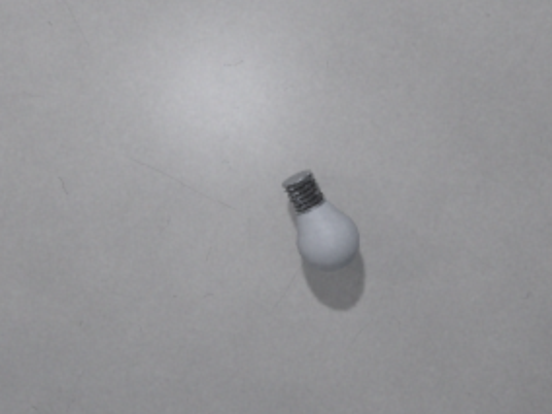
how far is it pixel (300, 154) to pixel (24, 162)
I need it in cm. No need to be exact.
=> 12 cm
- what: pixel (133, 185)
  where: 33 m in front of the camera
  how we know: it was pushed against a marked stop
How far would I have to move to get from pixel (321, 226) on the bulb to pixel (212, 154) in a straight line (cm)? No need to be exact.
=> 6 cm
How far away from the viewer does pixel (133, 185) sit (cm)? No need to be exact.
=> It looks closer to 33 cm, so I'd double-check that 33 m.
